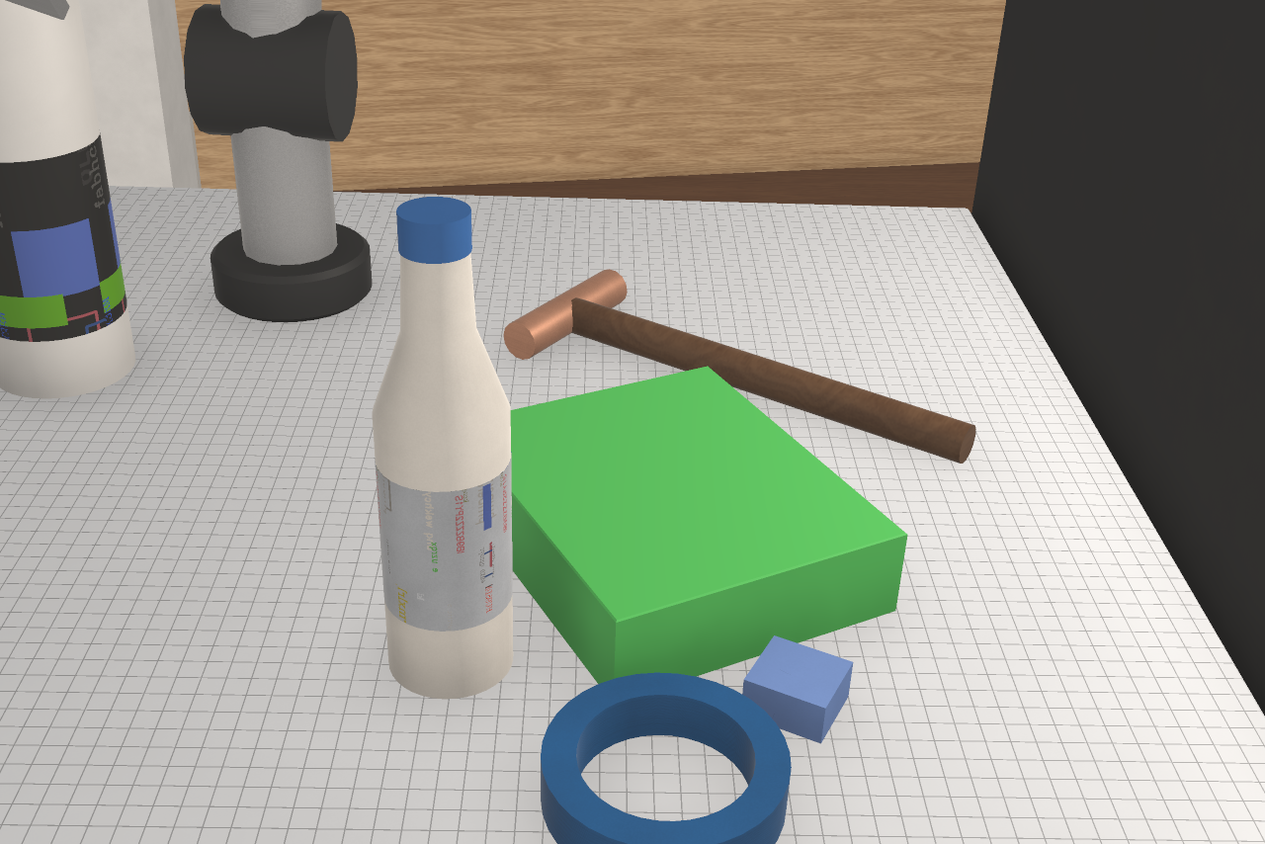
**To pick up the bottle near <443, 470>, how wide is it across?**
Probably around 58 mm.

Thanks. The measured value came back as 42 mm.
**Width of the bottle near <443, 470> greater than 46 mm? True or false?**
False

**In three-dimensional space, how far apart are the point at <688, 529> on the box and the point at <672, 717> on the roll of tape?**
I get 74 mm.

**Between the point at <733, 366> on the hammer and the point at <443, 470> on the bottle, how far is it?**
I get 255 mm.

